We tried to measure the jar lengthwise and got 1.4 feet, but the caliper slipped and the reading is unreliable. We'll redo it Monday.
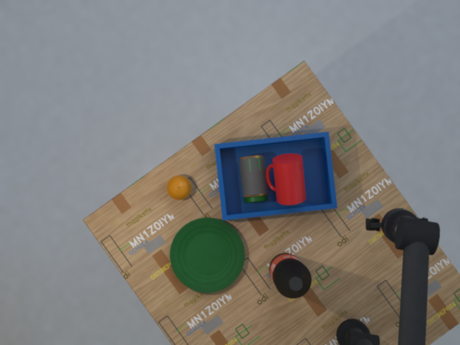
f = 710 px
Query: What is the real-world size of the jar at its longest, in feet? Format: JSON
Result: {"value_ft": 0.4}
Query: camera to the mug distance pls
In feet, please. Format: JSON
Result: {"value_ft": 5.9}
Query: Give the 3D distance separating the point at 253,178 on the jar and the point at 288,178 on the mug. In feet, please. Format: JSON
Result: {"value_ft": 0.4}
